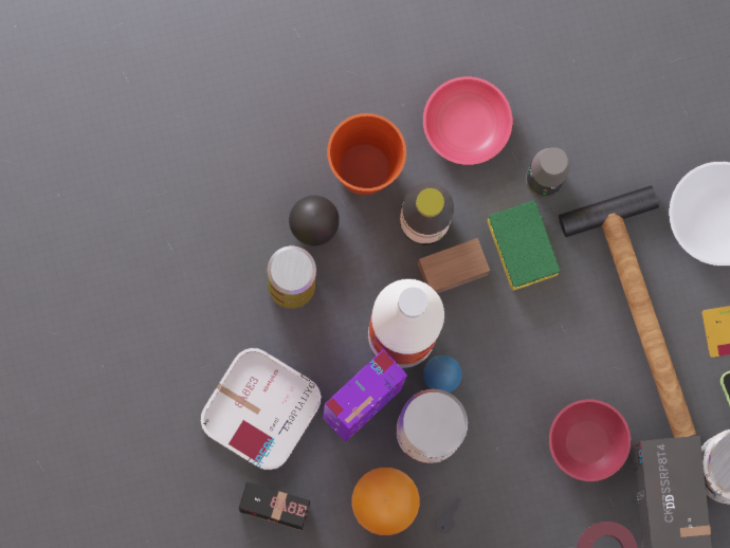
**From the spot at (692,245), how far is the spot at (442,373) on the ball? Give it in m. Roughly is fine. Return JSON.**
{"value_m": 0.3}

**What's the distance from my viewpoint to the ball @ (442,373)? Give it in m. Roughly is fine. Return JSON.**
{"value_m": 3.2}

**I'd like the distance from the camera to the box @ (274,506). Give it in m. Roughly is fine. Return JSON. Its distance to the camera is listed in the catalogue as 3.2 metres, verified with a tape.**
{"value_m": 3.2}

